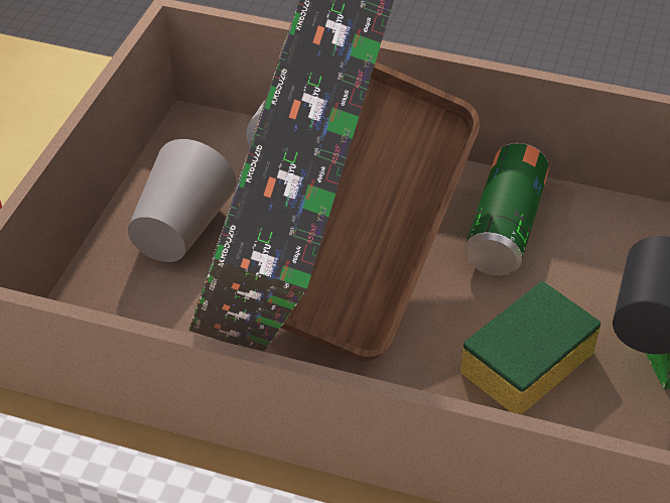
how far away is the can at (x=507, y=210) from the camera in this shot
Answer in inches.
42 inches
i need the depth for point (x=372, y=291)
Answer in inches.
40.4 inches
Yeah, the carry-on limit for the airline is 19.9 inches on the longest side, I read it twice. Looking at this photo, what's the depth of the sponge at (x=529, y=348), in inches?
38.3 inches
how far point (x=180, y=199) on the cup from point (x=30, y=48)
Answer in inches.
14.8 inches
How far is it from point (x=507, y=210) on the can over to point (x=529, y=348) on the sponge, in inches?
5.9 inches
